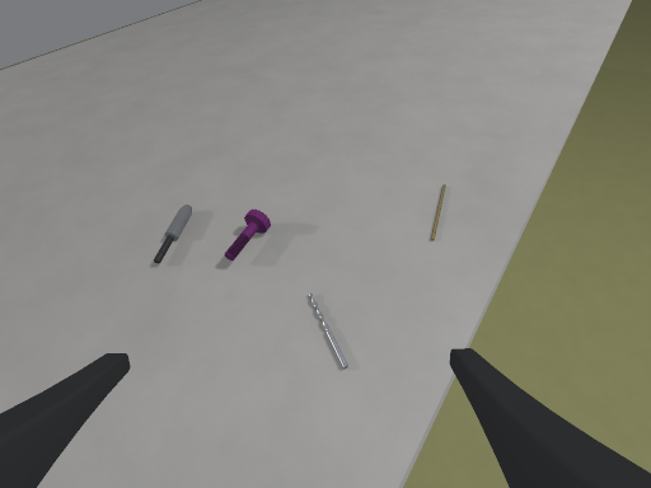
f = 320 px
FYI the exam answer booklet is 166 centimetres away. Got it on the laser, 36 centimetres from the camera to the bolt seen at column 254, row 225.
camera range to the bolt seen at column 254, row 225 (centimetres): 36
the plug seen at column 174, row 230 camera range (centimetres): 37.5
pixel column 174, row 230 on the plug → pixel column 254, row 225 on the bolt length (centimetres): 9.8
